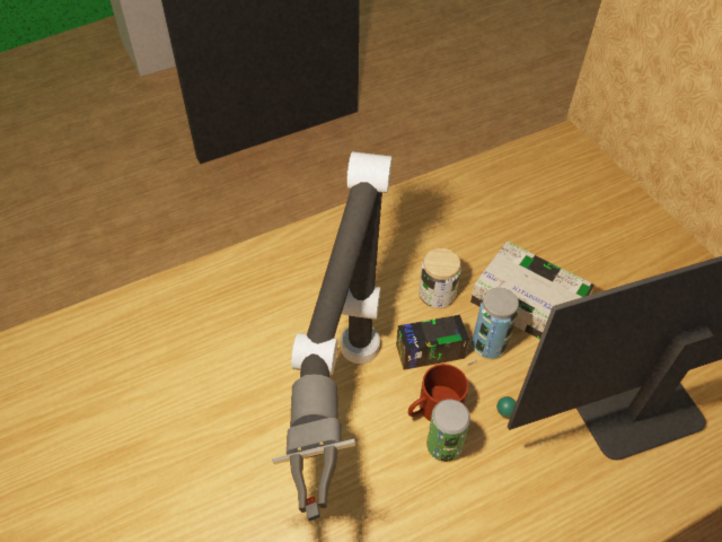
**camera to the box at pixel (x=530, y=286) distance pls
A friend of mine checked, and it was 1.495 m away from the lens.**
1.495 m

